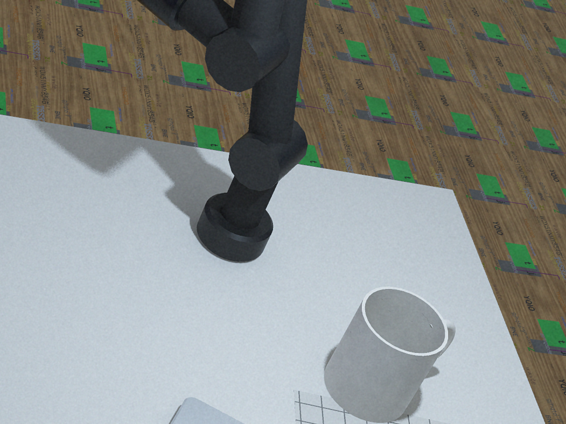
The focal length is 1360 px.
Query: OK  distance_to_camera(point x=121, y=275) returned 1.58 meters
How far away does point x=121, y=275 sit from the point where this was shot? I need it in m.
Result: 1.58
